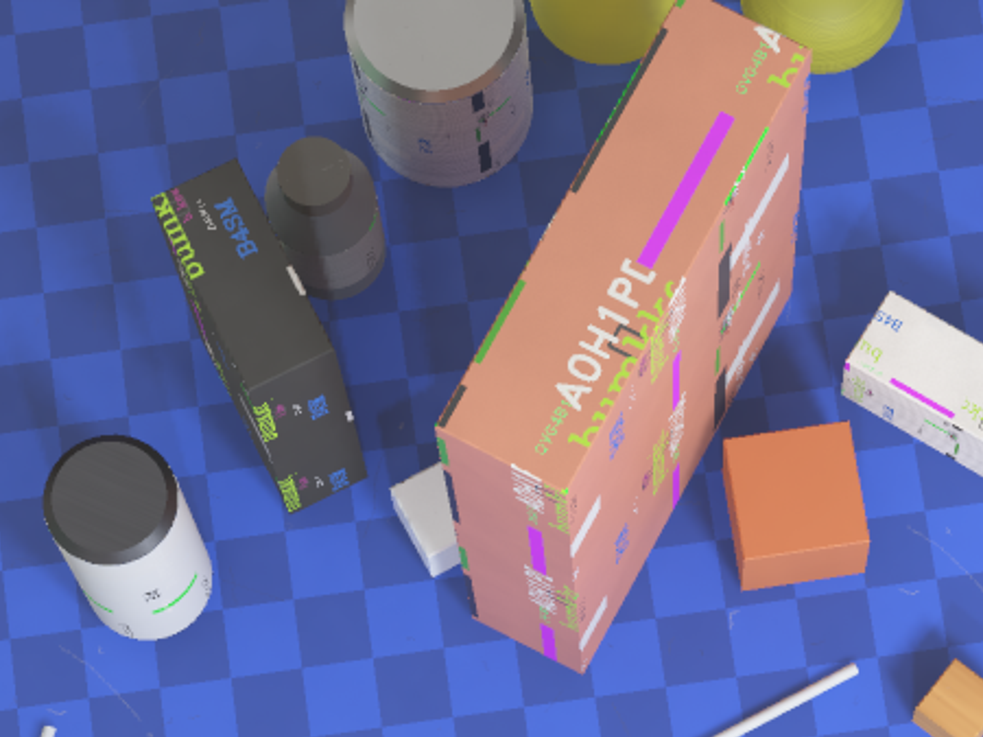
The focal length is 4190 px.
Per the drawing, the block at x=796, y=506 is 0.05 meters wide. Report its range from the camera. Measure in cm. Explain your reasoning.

Physical span = 5.0 cm (as stated)
Endpoints: (731, 515), (861, 495)
Span in pixels = sqrt((861 - 731)**2 + (515 - 495)**2) = 132 px
Distance = focal length * physical span / span in pixels = 4190 * 5.0 / 132 = 158.7 cm
